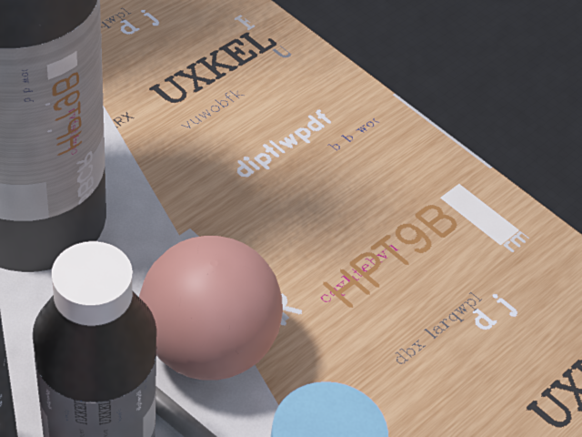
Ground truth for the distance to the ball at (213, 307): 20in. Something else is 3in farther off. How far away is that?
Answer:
23in
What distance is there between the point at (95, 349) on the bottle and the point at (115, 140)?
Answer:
8.3in
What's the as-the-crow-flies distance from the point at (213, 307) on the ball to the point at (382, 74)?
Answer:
51in
